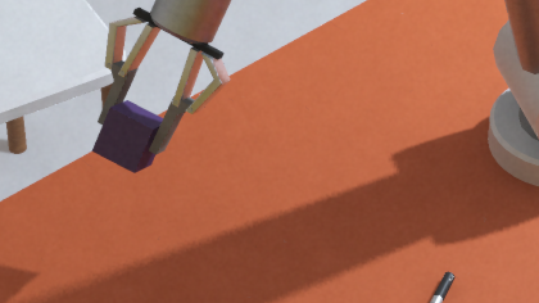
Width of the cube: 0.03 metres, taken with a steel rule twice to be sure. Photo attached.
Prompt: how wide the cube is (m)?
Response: 0.03 metres

